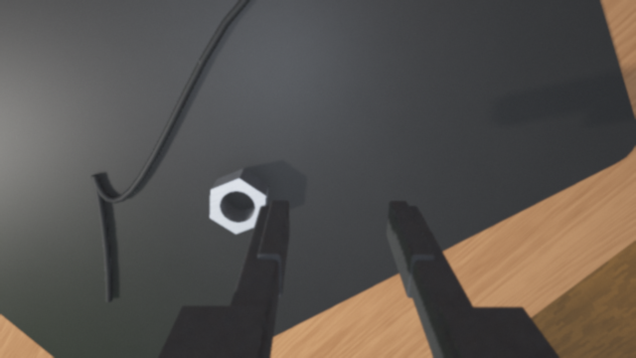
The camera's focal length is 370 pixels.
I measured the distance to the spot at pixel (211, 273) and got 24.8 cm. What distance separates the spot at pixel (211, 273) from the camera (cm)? 24.8
